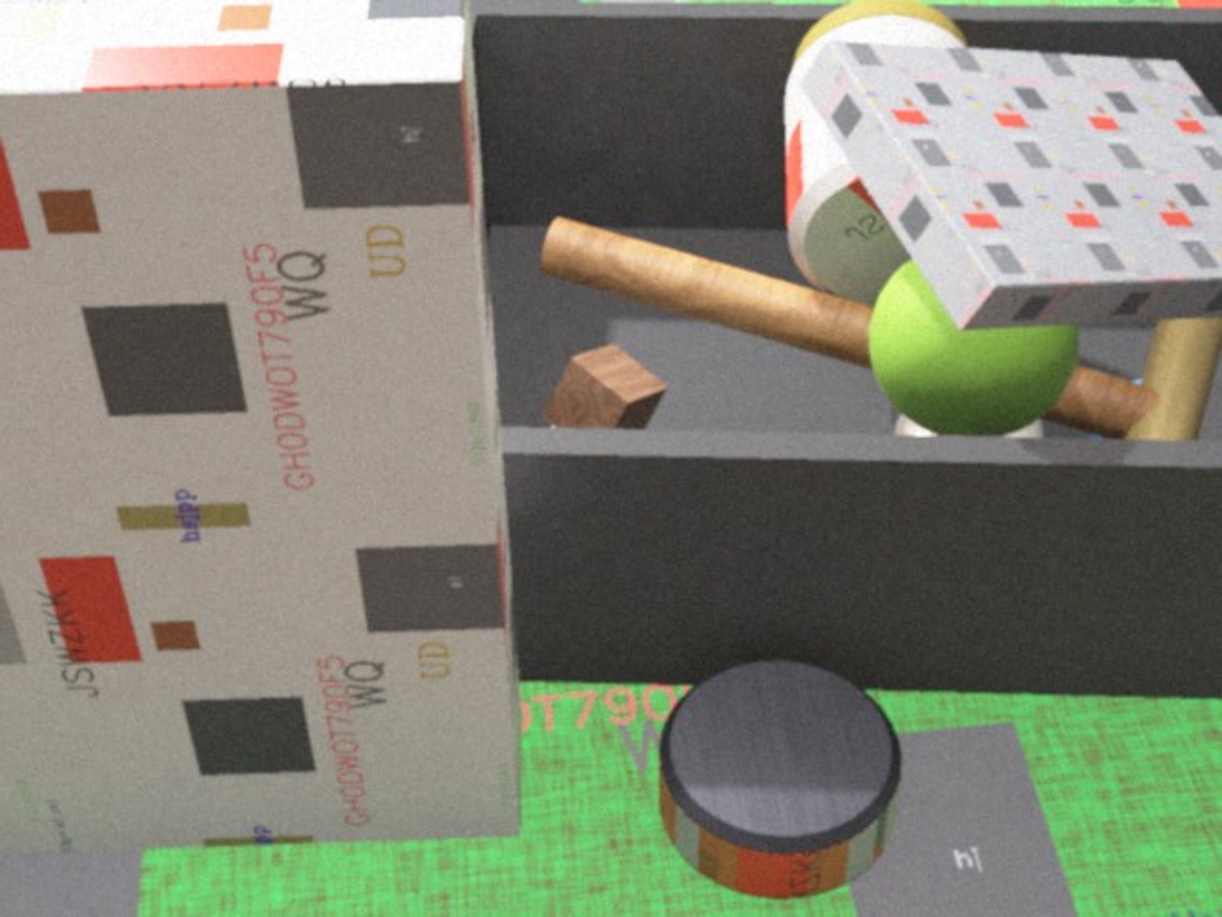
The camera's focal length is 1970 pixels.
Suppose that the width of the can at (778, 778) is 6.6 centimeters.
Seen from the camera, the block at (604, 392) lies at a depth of 59.1 centimeters.
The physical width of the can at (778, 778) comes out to 6.6 centimeters.
